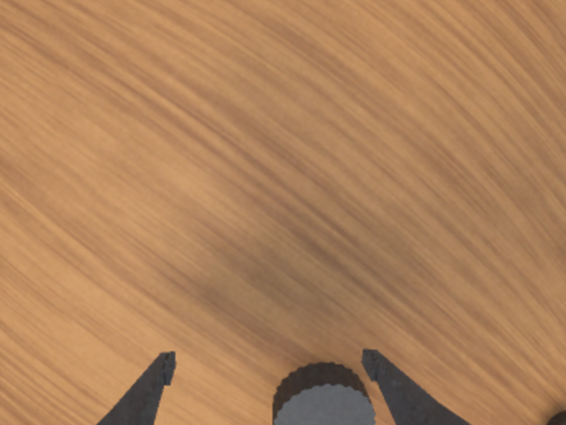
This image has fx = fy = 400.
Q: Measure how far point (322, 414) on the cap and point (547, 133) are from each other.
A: That's roughly 8 inches.
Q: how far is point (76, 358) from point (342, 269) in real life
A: I get 6.3 inches.
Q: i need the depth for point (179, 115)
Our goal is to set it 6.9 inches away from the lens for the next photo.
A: 7.3 inches from the camera.
